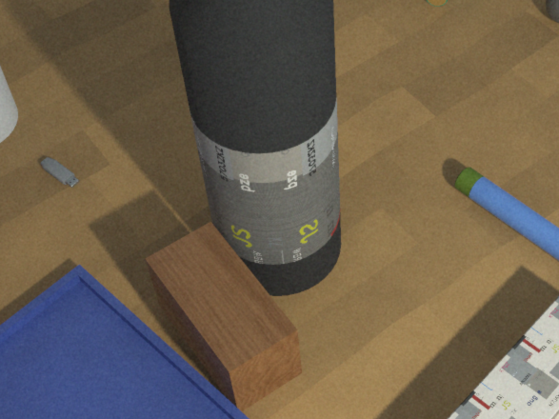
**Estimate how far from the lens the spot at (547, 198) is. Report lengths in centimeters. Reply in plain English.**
In camera coordinates, the spot at (547, 198) has a depth of 76.6 cm.

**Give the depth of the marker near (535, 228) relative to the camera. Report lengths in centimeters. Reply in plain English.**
The marker near (535, 228) sits 73 cm from the camera.

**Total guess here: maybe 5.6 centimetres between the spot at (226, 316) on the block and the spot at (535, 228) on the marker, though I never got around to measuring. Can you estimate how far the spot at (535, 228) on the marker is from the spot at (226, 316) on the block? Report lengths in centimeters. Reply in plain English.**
A straight line from the spot at (226, 316) on the block to the spot at (535, 228) on the marker would be 23.1 cm long.

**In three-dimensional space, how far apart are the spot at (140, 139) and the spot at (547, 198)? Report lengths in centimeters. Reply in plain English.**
Measured in 3D, the distance from the spot at (140, 139) to the spot at (547, 198) is 31.3 cm.

